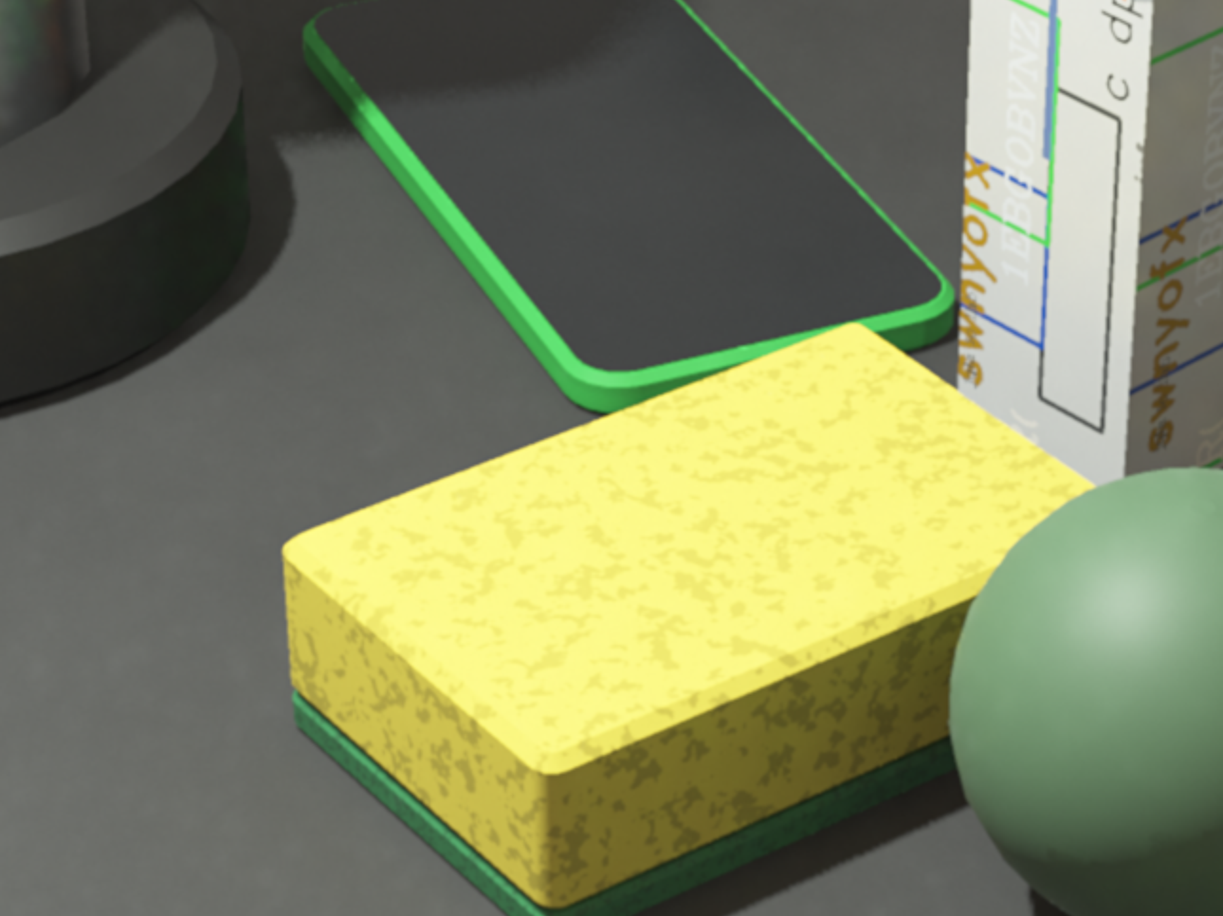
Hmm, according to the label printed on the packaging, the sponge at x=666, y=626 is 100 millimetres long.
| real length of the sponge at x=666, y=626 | 100 millimetres |
